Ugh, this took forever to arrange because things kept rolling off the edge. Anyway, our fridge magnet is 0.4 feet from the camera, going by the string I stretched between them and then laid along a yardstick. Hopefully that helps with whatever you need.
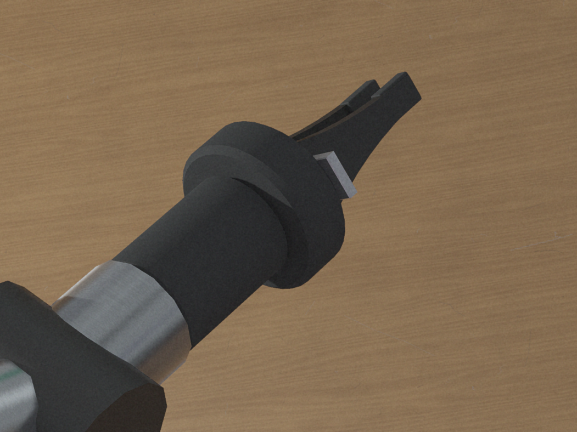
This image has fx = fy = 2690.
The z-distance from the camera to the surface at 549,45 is 7.4 feet.
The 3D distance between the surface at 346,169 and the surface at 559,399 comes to 2.9 feet.
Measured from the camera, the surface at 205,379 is 7.2 feet away.
